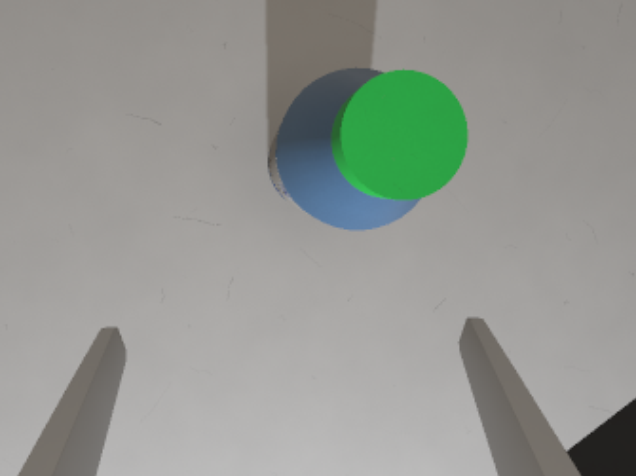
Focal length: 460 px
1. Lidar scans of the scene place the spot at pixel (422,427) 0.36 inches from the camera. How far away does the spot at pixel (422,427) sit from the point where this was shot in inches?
That 0.36 inches doesn't fit this picture. I'd estimate 11.2 inches.
